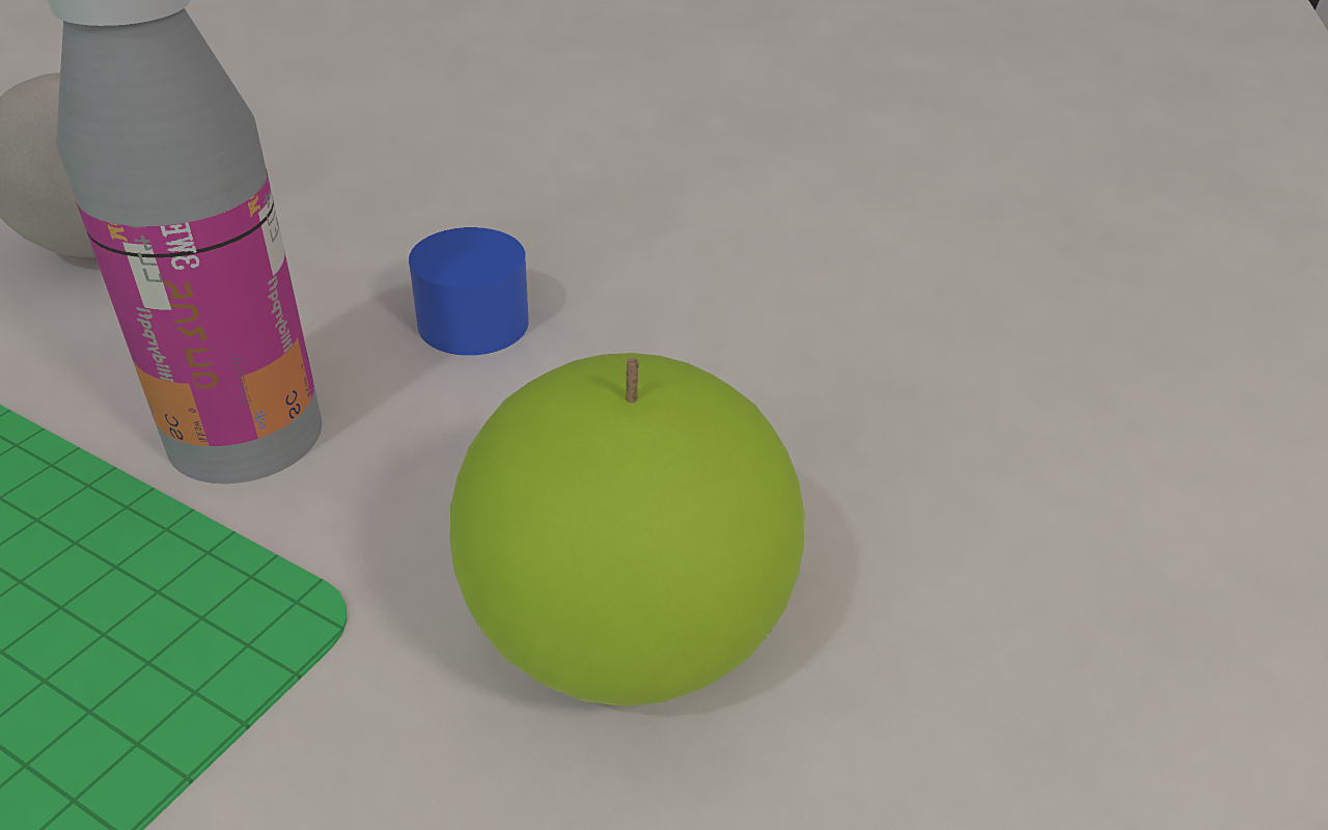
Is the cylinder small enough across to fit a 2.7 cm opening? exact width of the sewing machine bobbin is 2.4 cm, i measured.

No.

